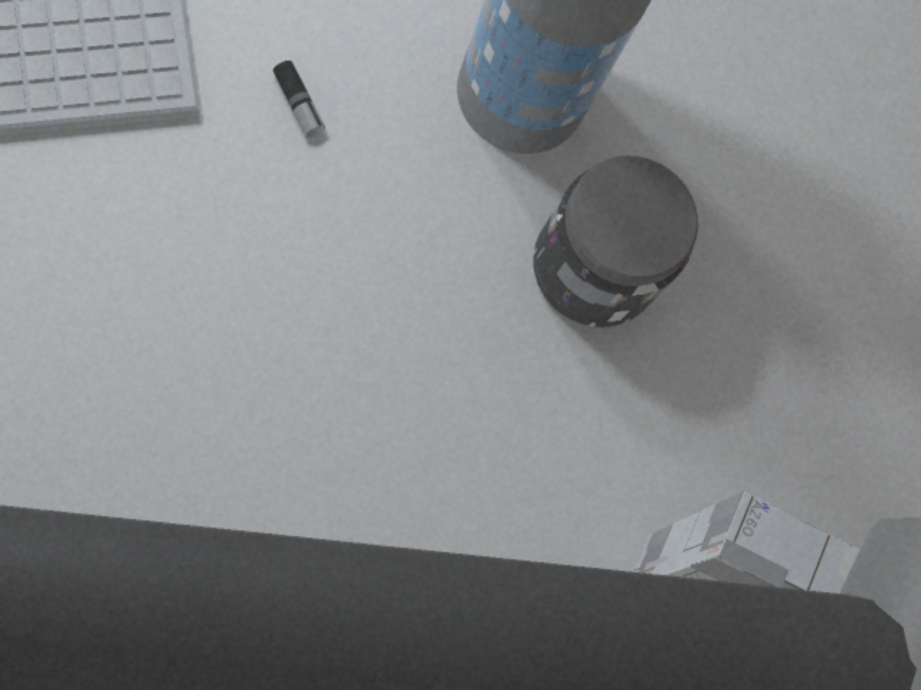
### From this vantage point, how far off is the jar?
83.1 centimeters.

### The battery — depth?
91.2 centimeters.

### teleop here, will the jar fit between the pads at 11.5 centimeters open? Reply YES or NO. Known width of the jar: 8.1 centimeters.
YES.

